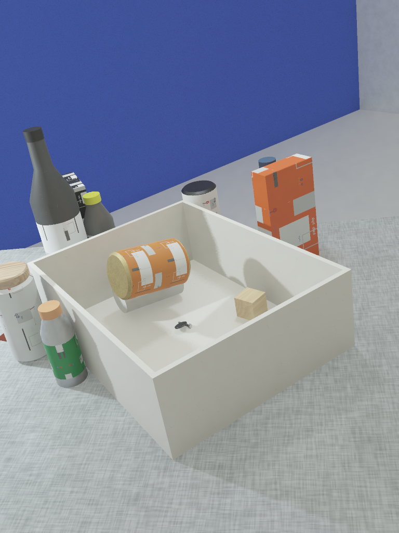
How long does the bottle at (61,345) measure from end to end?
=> About 12.8 cm.
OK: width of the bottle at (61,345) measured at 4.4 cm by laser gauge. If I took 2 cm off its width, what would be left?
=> 2.4 cm.
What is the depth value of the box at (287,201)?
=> About 96.4 cm.
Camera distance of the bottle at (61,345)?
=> About 79.7 cm.
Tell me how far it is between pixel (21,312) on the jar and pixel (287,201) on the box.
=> About 45.1 cm.
